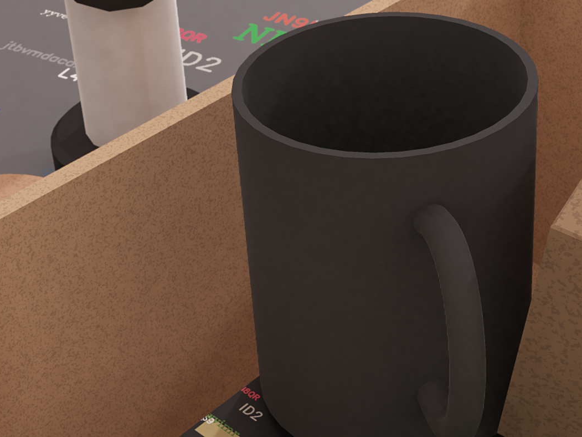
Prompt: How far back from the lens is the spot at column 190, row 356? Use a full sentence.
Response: The spot at column 190, row 356 sits 56.3 cm from the camera.

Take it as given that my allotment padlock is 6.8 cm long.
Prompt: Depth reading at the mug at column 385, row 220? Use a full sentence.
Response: The range from the camera to the mug at column 385, row 220 is 40.8 cm.

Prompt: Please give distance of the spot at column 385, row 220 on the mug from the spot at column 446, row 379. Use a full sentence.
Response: The direct distance between the spot at column 385, row 220 on the mug and the spot at column 446, row 379 works out to 6.3 cm.

